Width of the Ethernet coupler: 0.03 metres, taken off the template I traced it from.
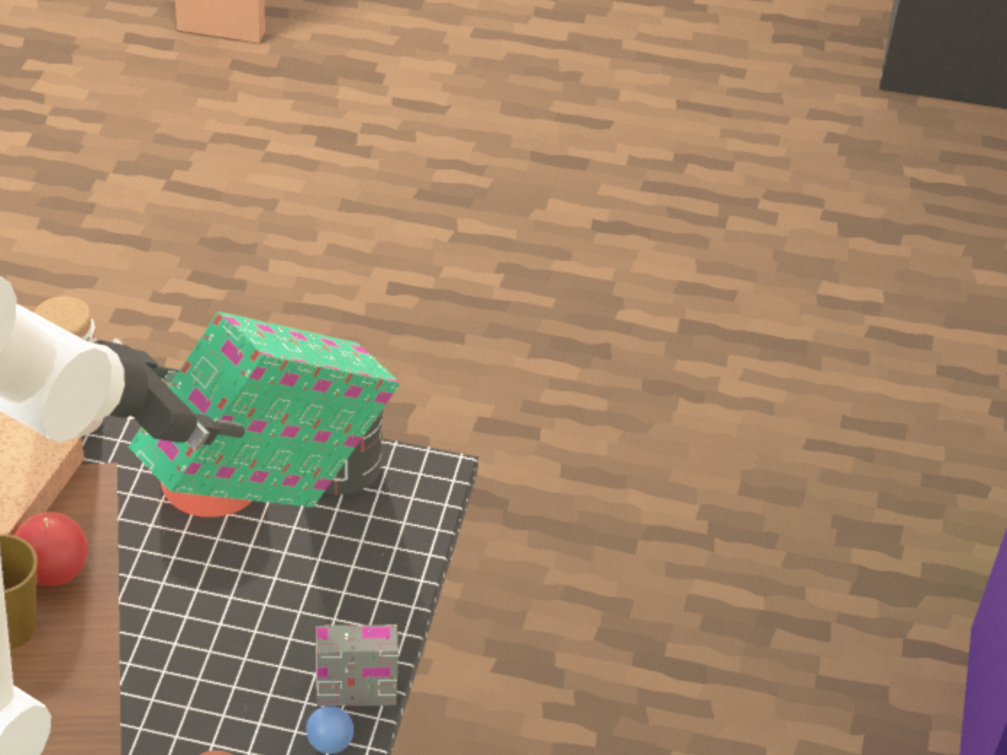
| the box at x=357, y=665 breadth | 0.07 metres |
